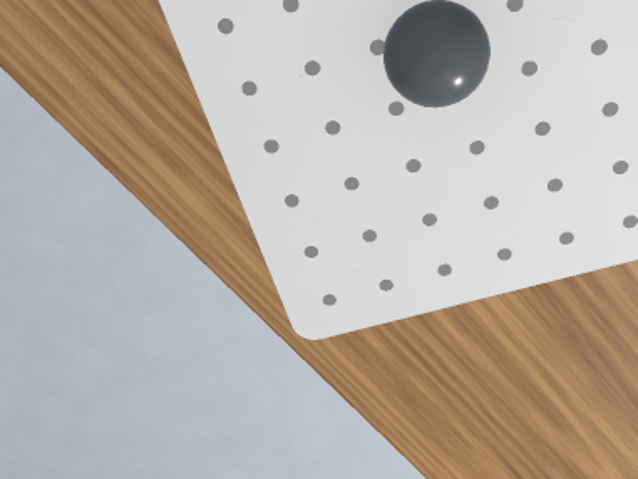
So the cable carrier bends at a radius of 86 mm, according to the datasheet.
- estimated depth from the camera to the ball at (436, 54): 330 mm
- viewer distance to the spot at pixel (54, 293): 1442 mm
